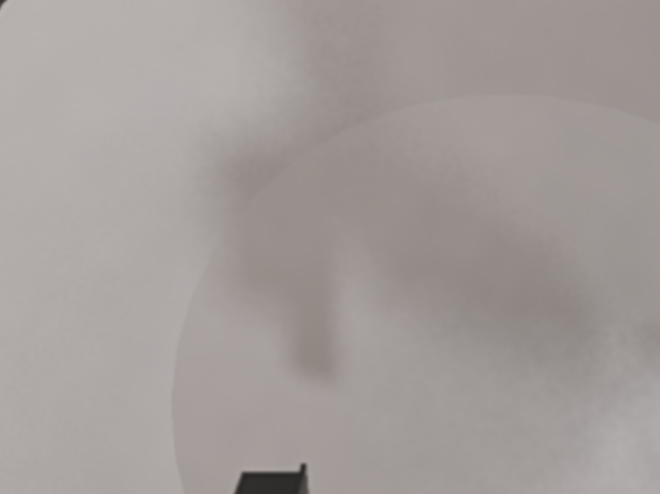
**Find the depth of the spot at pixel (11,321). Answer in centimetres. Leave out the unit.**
17.6

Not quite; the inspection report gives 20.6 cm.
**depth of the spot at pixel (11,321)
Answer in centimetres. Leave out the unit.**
20.6

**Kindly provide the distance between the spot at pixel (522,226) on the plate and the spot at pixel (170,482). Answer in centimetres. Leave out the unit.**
11.2

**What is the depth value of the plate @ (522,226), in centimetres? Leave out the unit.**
17.1

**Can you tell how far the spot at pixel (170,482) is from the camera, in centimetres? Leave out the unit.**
21.8

